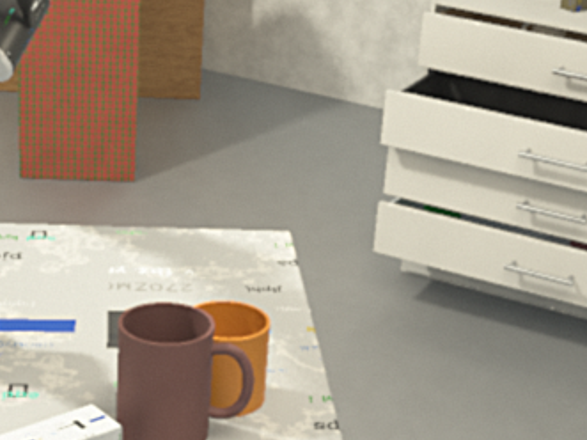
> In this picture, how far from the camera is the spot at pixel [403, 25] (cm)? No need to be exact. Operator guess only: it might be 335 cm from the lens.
approximately 399 cm
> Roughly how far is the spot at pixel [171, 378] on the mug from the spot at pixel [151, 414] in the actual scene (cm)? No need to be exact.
approximately 4 cm
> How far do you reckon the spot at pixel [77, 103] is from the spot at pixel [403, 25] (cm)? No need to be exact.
approximately 107 cm
